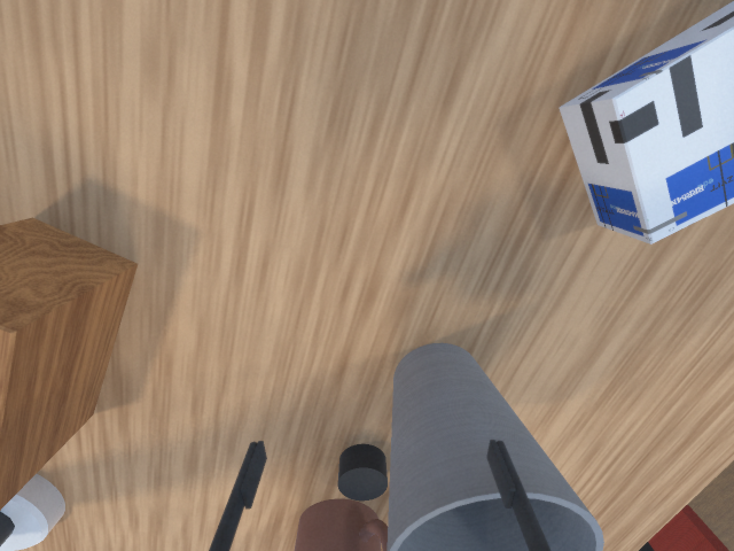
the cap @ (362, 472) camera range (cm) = 24.4
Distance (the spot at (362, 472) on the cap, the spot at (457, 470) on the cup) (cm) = 14.2
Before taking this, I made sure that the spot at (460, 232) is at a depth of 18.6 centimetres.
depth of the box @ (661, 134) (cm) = 13.1
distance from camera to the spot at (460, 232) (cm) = 18.6
